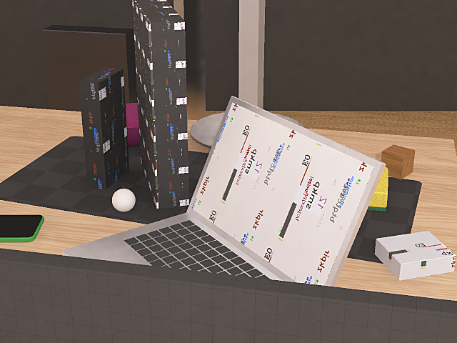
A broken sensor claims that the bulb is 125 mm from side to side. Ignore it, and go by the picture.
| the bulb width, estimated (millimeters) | 36 |
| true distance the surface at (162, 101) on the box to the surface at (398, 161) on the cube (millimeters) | 443 |
